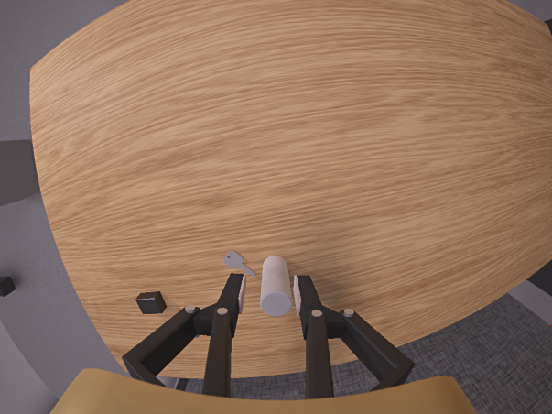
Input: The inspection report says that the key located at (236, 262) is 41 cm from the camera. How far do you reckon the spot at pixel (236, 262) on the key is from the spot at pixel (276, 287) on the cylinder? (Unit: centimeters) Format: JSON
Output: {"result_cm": 12.2}
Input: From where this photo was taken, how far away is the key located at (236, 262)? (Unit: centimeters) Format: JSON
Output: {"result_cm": 41}
